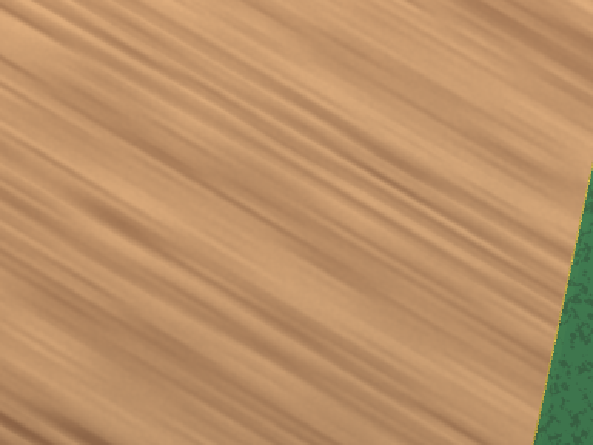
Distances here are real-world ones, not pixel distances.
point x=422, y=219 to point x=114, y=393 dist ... 5.3 cm.
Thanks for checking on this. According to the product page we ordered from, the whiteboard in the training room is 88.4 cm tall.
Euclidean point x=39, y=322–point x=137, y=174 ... 2.7 cm.
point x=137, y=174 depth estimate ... 58.5 cm.
